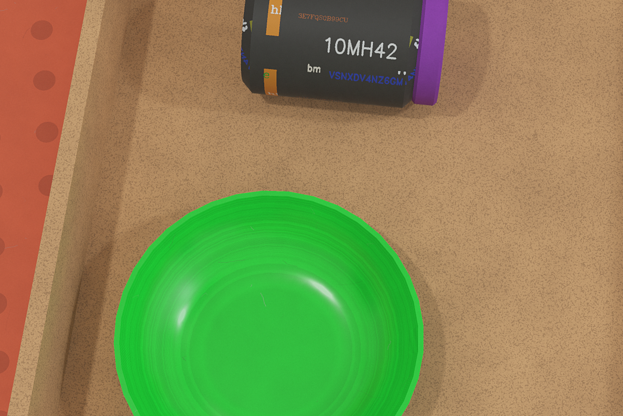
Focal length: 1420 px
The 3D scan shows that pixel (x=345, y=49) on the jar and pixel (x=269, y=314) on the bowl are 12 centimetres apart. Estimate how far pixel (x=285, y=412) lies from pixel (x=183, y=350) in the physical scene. approx. 5.2 centimetres
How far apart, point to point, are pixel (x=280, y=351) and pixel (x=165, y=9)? approx. 17.9 centimetres
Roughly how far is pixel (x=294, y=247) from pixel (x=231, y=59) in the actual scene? approx. 10.2 centimetres
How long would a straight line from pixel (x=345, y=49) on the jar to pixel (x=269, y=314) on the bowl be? 12 centimetres
